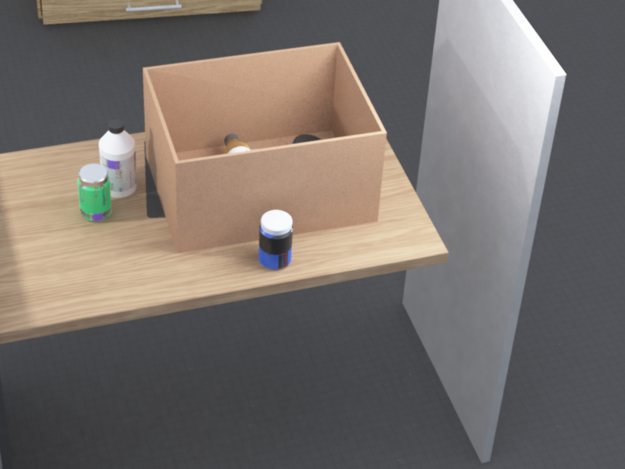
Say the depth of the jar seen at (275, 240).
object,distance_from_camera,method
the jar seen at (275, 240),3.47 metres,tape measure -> 3.47 metres
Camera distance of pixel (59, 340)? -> About 4.51 metres
